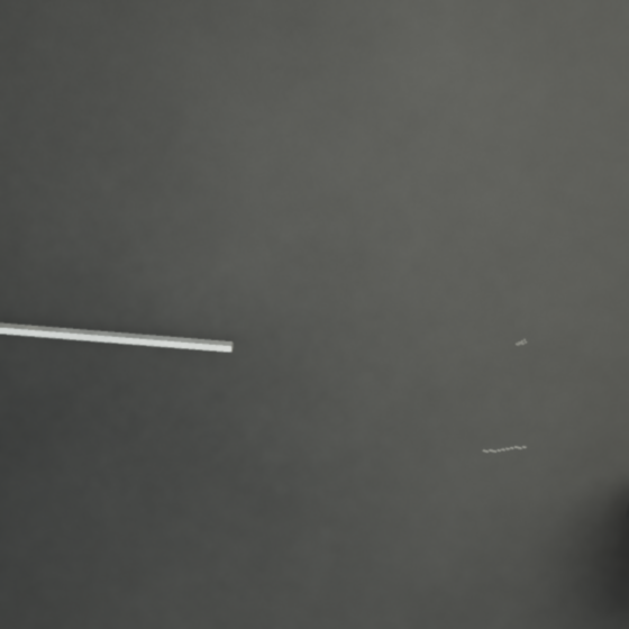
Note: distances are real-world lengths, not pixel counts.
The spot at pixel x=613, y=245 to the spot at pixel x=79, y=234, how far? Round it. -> Around 0.16 m, point to point.
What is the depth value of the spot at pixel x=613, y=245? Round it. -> The spot at pixel x=613, y=245 sits about 0.17 m away.
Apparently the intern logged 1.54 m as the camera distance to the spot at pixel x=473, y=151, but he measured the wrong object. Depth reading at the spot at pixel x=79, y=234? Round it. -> About 0.17 m.
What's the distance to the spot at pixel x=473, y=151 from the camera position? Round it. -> The depth is 0.16 m.
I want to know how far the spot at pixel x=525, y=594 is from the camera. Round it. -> That's 0.21 m.
